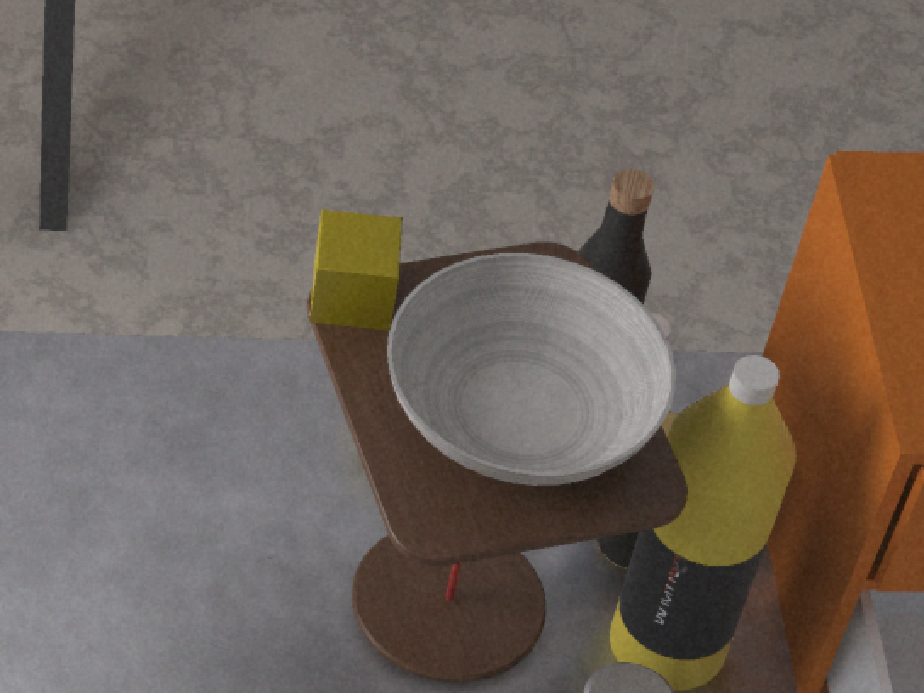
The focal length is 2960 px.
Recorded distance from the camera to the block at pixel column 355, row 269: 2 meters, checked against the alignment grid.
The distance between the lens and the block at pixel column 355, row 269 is 2 meters.
